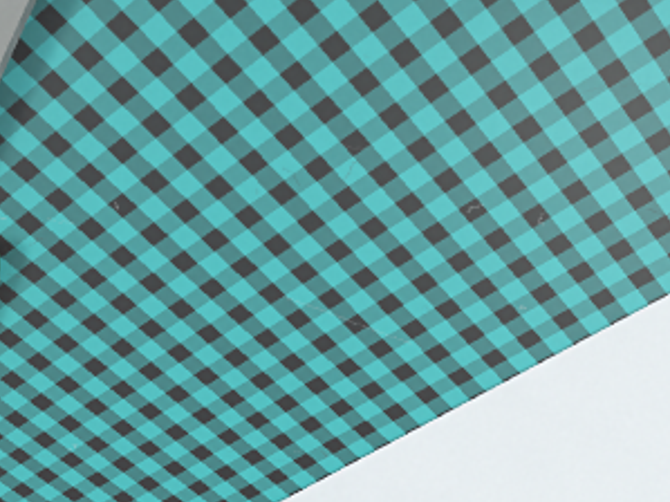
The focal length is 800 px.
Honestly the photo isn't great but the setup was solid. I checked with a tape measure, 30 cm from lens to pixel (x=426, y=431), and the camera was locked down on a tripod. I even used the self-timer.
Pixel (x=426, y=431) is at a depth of 30 cm.
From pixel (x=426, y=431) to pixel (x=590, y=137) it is 12.5 cm.
